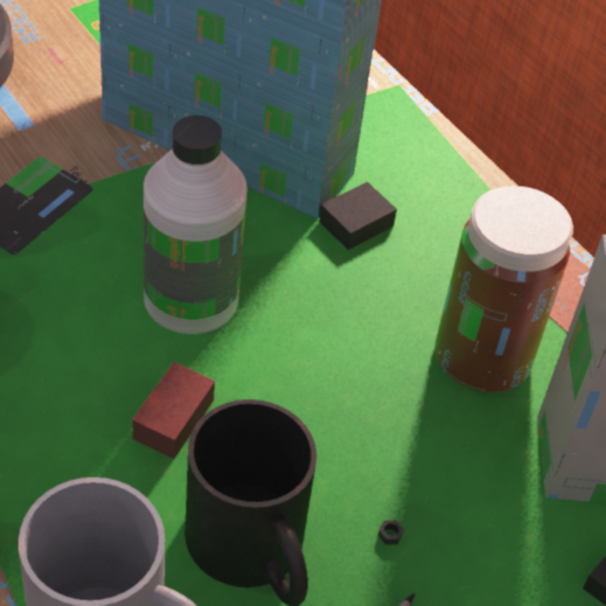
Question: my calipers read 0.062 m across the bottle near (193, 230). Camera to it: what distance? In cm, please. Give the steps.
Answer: True span = 6.2 cm (your figure)
Endpoints: (144, 224), (243, 224)
Span in the image = 243 − 144 = 99 px
Focal length ≈ 1390 px
Depth = focal length × true span / span in the image = 1390 × 6.2 / 99 = 87.1 cm
